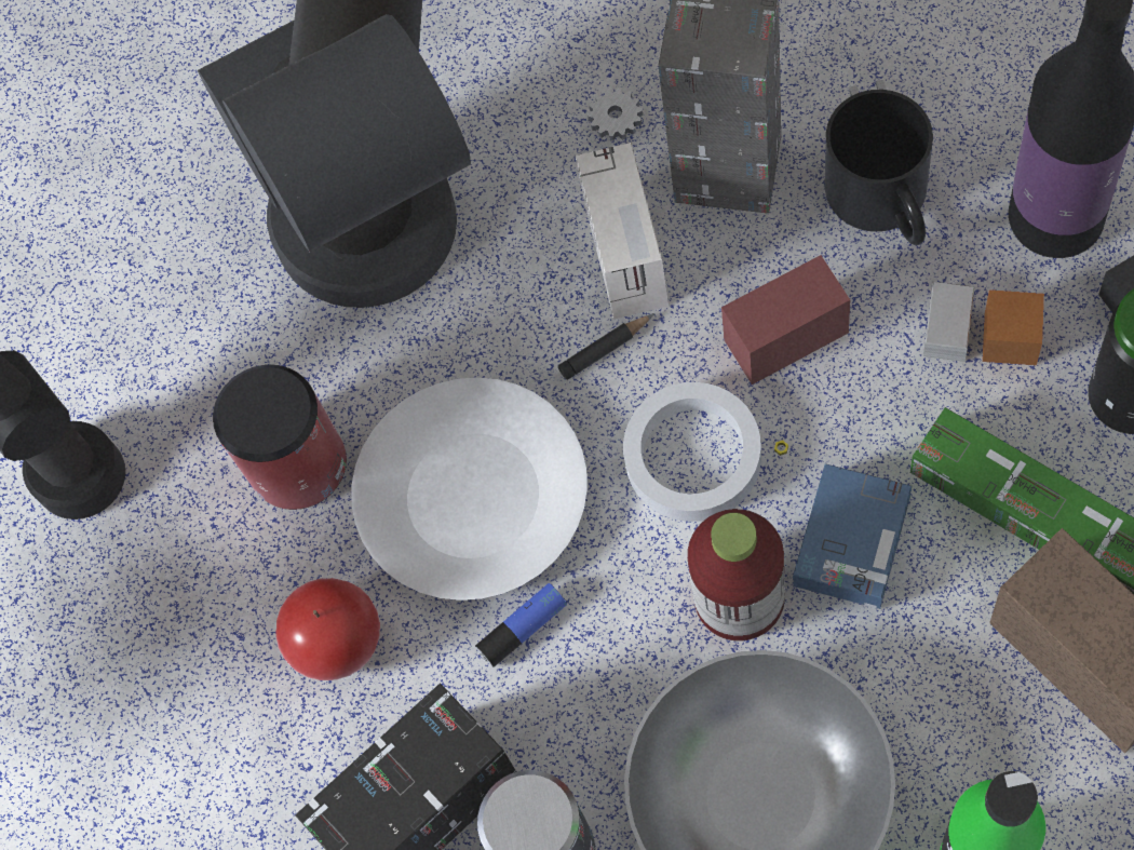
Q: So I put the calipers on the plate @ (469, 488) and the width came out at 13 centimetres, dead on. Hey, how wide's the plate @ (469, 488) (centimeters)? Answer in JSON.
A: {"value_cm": 13}
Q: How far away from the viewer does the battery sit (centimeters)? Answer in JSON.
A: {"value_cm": 112}
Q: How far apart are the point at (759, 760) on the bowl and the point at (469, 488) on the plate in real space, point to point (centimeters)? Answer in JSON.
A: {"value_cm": 22}
